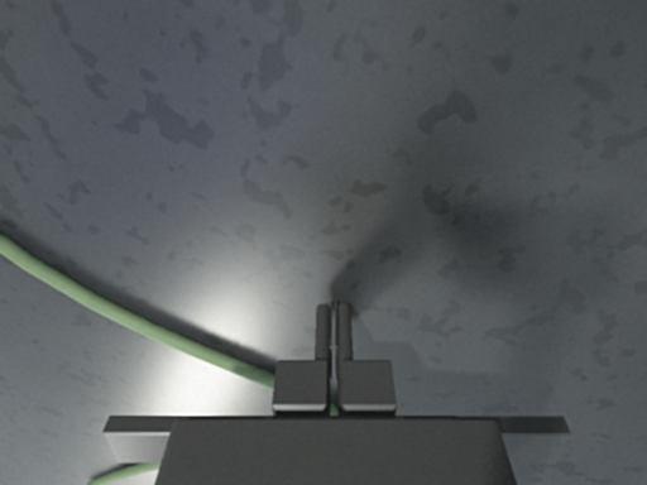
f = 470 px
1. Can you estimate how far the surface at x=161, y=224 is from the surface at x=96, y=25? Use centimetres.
6.5 centimetres.
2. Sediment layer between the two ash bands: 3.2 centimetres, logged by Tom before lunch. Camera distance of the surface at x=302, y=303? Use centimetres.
17.4 centimetres.
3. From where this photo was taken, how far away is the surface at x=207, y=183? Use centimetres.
14.8 centimetres.
